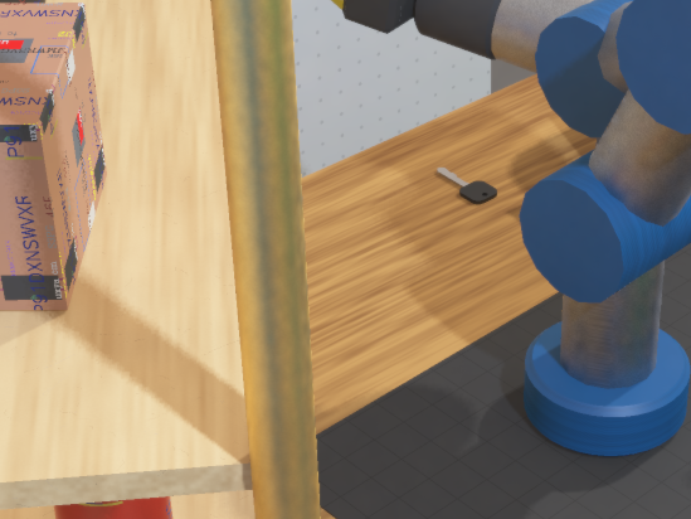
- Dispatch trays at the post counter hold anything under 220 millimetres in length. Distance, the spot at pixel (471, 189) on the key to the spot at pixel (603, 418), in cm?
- About 27.9 cm
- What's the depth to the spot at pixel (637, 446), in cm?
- About 94.3 cm
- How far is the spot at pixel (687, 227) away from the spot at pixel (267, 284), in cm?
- About 43.3 cm
